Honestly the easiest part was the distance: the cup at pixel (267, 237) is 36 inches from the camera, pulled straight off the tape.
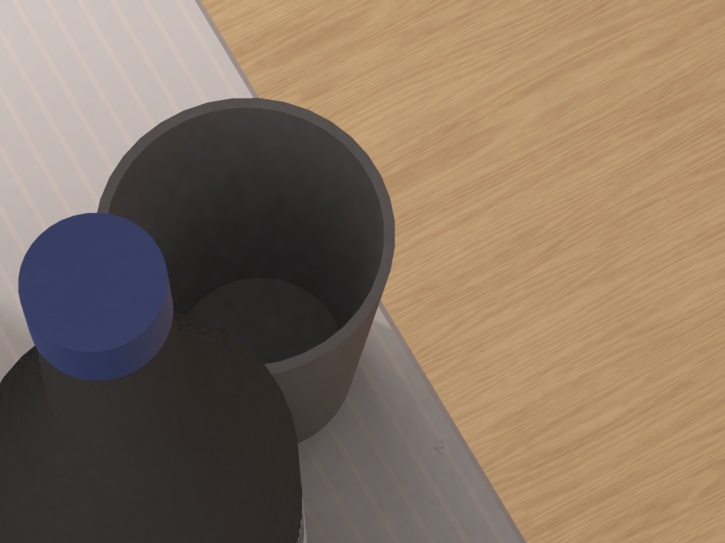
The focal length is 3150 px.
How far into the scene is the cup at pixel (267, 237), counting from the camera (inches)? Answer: 36
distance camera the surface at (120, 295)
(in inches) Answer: 24.4
